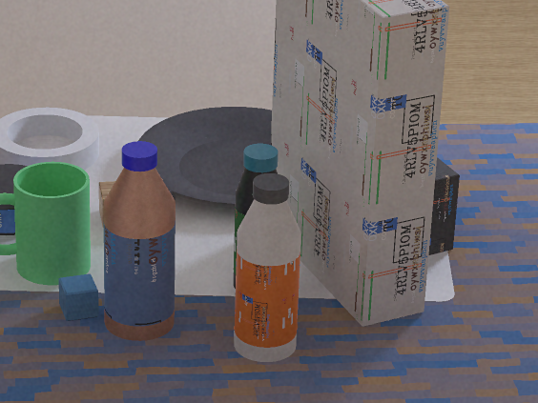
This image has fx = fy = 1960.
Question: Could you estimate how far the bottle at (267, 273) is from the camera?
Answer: I'd estimate 1.62 m.

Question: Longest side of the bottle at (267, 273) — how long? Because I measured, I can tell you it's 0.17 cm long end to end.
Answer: 0.17 cm can't be right. It looks like about 0.17 m.

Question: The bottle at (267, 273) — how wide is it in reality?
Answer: Looks like 0.05 m.

